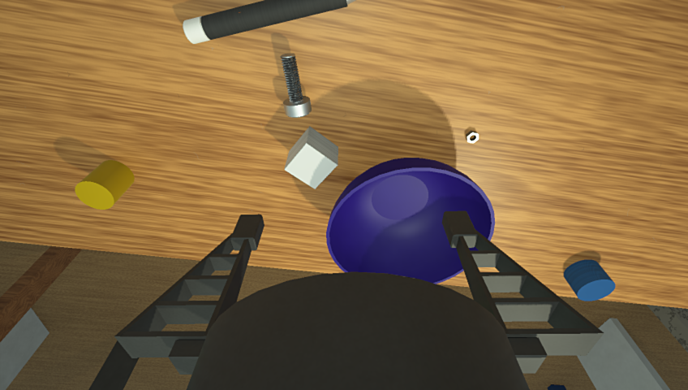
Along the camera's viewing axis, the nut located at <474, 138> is 30.1 centimetres out.
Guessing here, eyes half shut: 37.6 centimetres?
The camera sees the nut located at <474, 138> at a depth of 30.1 centimetres.
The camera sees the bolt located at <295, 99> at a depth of 26.3 centimetres.
